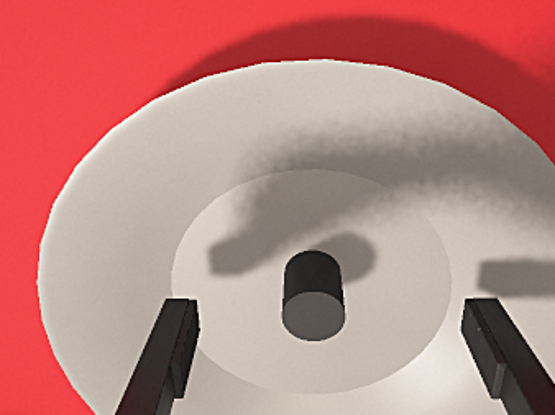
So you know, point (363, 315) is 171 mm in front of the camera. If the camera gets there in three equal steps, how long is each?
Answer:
57 mm
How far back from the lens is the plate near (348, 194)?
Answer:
about 149 mm
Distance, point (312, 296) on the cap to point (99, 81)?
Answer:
about 85 mm
